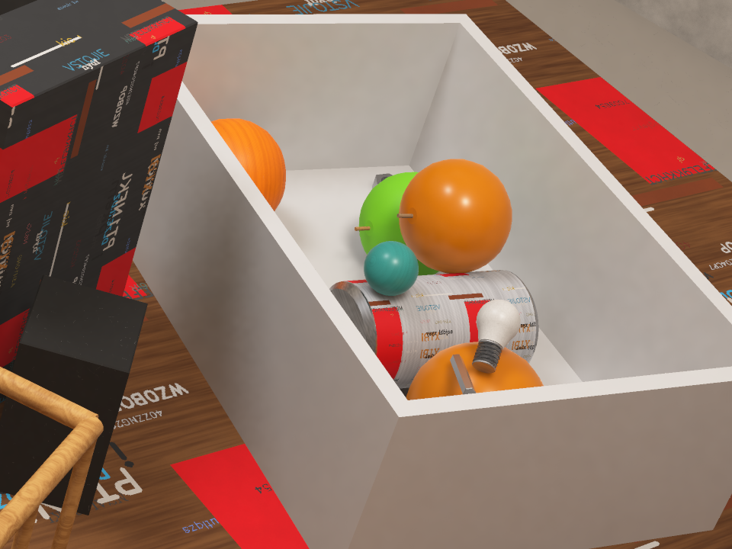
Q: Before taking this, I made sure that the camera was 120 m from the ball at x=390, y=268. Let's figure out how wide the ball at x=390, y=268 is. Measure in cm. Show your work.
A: 120 m can't be right, so I'll go by the picture.
Depth: about 120.4 cm
Edges: (364, 268), (418, 268)
Size in the image = 418 - 364 = 54 px
Focal length: about 2100 px
Actual size = depth * size in the image / focal length = 120.4 * 54 / 2100 = 3.1 cm
